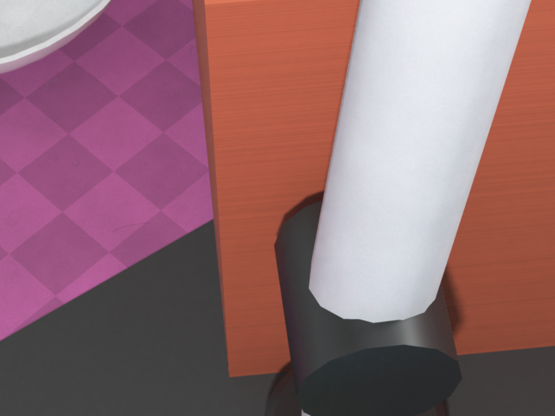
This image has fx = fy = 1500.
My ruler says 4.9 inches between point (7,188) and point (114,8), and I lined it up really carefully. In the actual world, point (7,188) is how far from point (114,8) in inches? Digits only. 4.9
